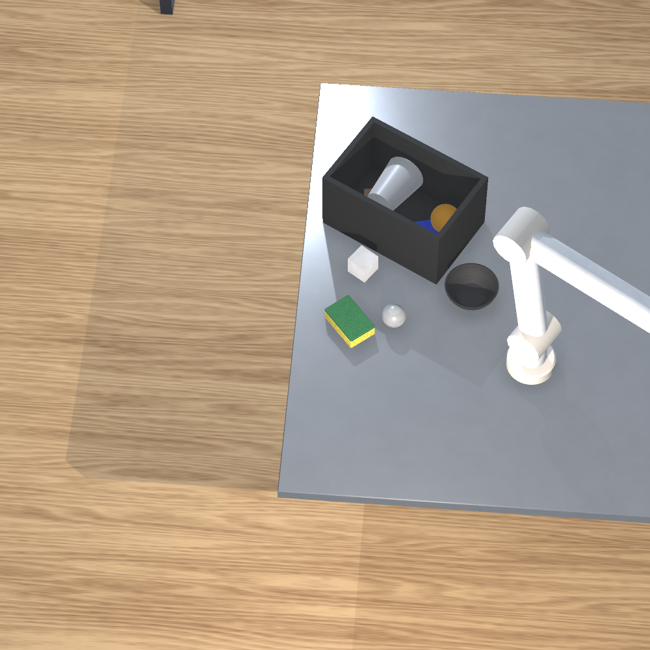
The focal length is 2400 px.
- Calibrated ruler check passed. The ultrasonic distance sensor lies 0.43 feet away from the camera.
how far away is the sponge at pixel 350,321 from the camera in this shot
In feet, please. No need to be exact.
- 17 feet
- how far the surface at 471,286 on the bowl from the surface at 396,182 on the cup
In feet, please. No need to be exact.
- 1 foot
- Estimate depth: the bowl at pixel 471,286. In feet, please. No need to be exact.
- 17 feet
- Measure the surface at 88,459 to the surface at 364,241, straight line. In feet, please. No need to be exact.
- 4 feet
